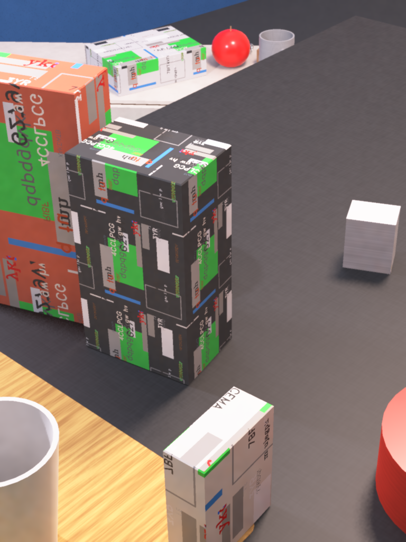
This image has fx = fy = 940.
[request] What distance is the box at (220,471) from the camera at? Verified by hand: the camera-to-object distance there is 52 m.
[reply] Roughly 52.5 cm. The 52 m figure must have the wrong number or unit.
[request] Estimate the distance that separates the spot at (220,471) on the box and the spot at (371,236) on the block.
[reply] 33.5 cm.
